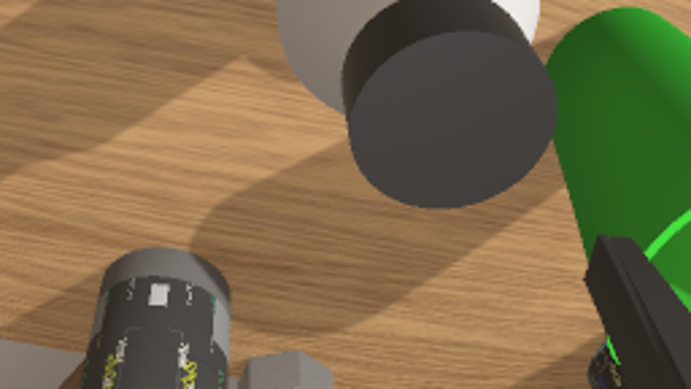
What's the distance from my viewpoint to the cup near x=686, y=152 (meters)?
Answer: About 0.154 meters
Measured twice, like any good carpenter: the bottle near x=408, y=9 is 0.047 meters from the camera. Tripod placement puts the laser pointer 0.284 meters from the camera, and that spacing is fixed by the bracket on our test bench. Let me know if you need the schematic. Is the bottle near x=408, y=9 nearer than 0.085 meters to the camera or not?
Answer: Yes
